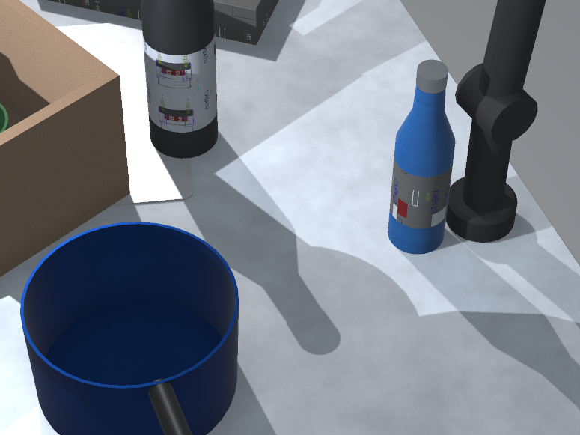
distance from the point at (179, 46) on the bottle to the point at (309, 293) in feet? About 0.9 feet.
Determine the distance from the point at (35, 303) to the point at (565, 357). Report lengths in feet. About 1.7 feet.
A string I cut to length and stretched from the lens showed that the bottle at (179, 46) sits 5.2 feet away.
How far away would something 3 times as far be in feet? 15.6 feet.
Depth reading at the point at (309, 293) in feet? About 5.2 feet.
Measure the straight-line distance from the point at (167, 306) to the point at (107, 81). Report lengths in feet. About 0.8 feet.
